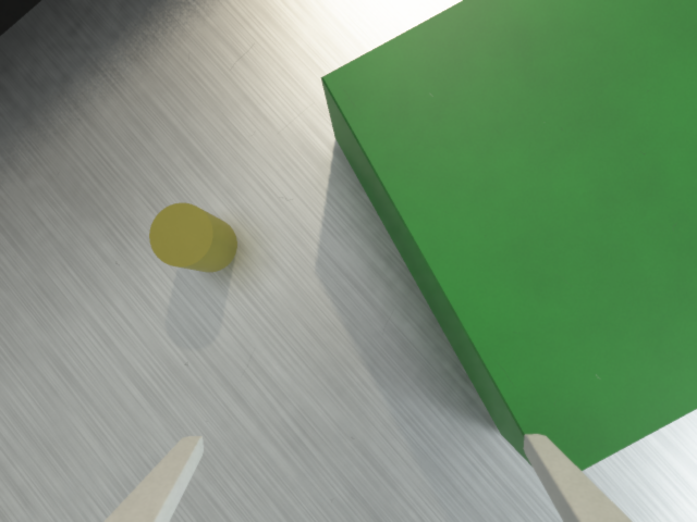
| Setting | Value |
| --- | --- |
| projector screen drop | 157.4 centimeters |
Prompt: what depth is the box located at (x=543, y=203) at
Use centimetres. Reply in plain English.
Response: I'd say 19.4 centimeters.

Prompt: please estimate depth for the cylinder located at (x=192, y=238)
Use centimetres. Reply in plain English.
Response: It's about 23.6 centimeters away.

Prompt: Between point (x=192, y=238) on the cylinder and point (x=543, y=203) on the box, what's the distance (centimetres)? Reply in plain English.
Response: Approximately 16.5 centimeters.

